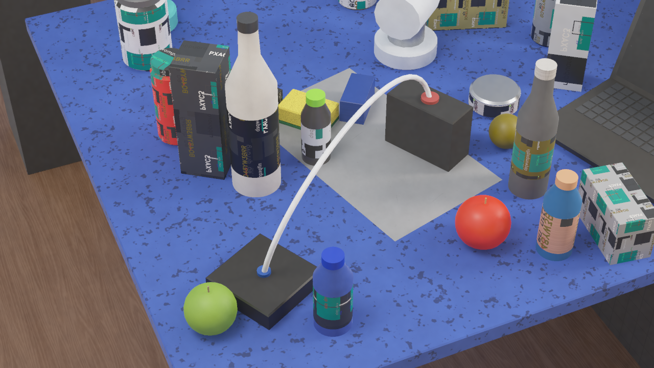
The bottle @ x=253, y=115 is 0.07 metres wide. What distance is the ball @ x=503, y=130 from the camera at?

1.68 metres

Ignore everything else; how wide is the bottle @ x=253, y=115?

0.07 metres

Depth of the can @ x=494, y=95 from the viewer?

1.76 metres

